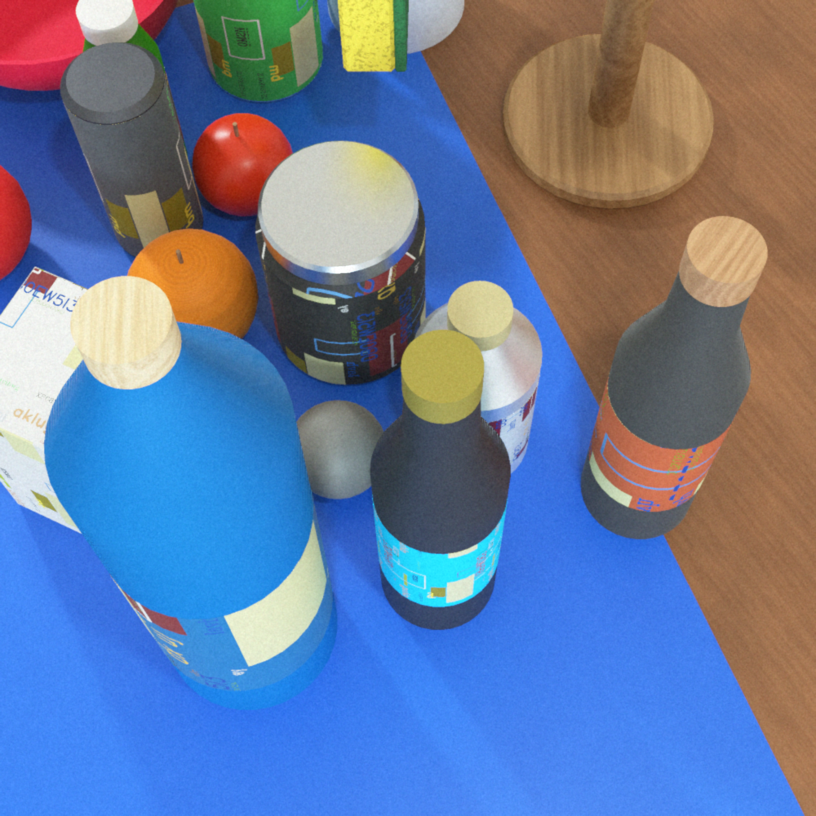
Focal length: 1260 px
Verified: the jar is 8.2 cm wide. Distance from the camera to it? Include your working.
Physical size ≈ 8.2 cm (from the question)
Opposite edges: (262, 263), (425, 261)
Size in pixels = √((425 − 262)² + (263 − 261)²) = 163 px
Distance = focal length × physical size / size in pixels = 1260 × 8.2 / 163 = 63.4 cm
